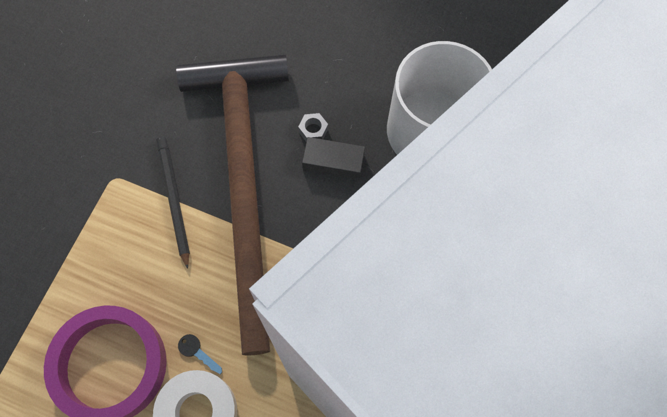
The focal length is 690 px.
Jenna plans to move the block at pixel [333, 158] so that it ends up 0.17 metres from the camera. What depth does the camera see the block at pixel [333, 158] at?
~0.663 metres
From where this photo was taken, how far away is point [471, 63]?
~0.636 metres
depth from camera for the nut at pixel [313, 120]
~0.69 metres
